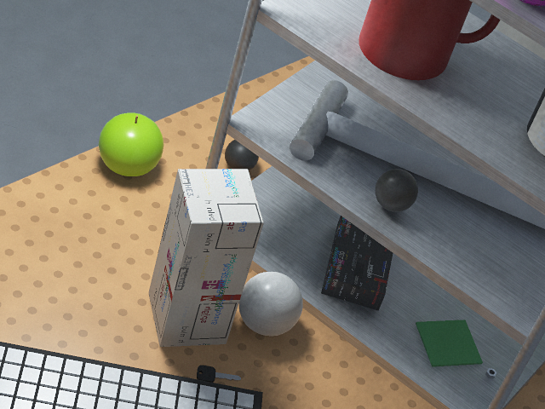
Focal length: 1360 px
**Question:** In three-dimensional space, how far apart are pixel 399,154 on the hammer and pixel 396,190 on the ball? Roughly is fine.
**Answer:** about 7 centimetres

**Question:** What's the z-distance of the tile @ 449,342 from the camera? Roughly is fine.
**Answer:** about 145 centimetres

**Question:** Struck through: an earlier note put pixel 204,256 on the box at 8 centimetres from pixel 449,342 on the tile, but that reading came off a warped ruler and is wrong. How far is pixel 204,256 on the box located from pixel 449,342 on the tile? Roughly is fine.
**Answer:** about 31 centimetres

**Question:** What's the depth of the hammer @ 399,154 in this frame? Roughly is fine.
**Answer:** about 139 centimetres

